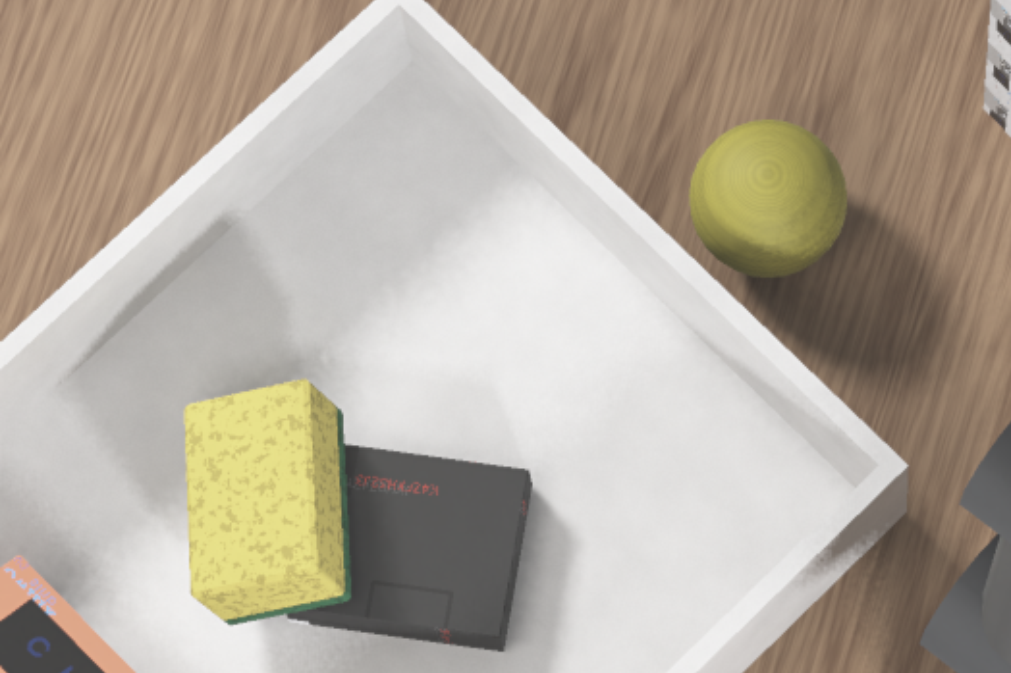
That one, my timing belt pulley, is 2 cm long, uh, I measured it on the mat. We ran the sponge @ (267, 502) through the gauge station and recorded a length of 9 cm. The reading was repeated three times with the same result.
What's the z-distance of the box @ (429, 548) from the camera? The depth is 218 cm.
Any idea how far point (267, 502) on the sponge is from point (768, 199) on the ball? It comes to 23 cm.
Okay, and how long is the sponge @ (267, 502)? 9 cm, going by the figure you gave.
